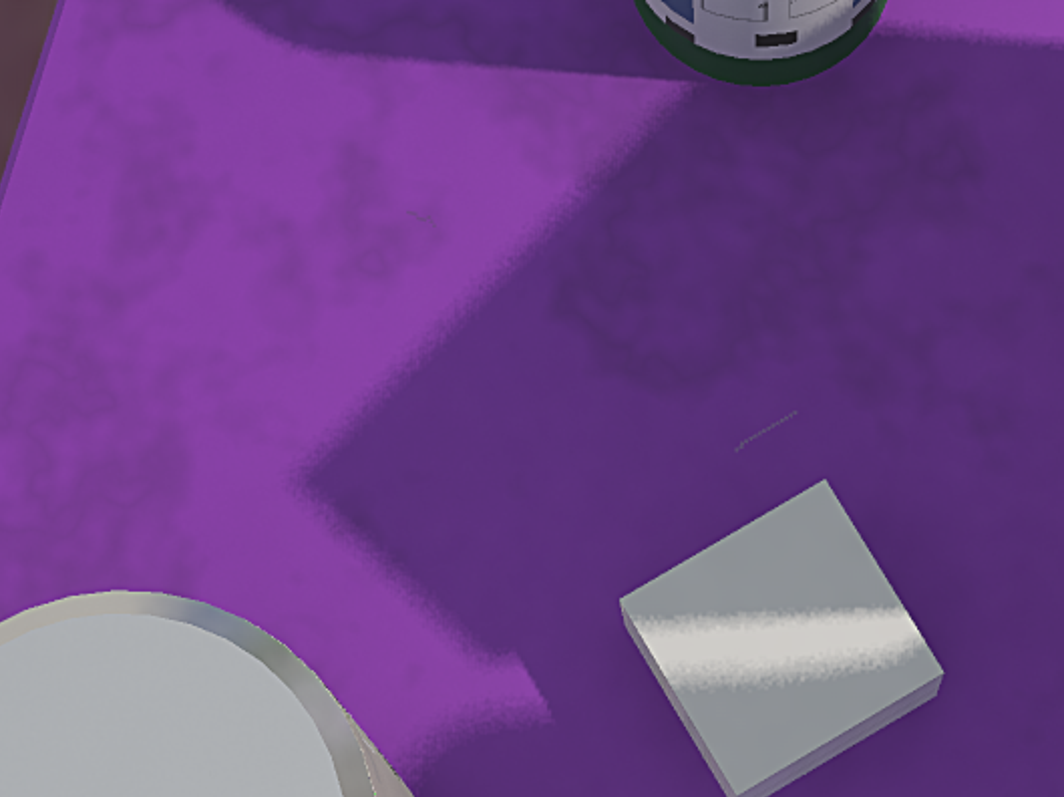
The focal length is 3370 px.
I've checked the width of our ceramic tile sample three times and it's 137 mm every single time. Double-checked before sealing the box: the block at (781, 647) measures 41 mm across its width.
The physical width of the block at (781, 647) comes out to 41 mm.
